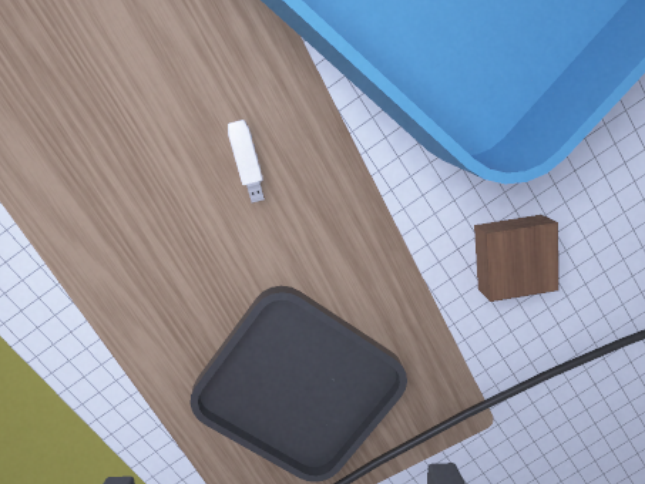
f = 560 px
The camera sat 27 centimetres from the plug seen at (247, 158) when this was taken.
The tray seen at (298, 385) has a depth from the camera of 31 centimetres.
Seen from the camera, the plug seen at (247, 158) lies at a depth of 27 centimetres.
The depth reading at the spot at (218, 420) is 31 centimetres.
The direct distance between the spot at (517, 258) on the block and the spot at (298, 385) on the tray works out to 14 centimetres.
